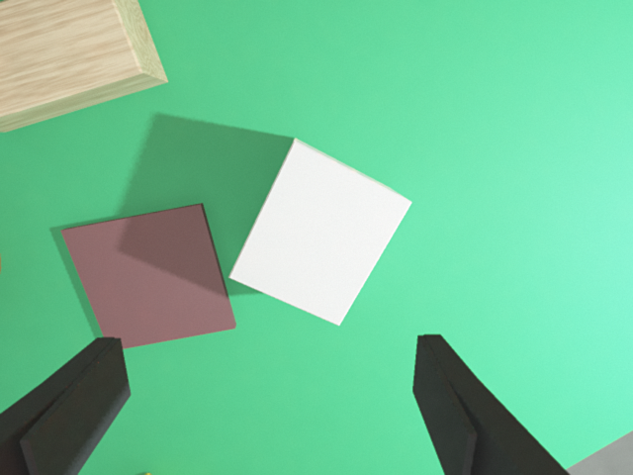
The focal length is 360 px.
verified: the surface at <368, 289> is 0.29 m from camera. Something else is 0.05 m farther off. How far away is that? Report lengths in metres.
0.34 m

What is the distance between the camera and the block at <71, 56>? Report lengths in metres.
0.195 m

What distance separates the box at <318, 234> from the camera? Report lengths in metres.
0.215 m

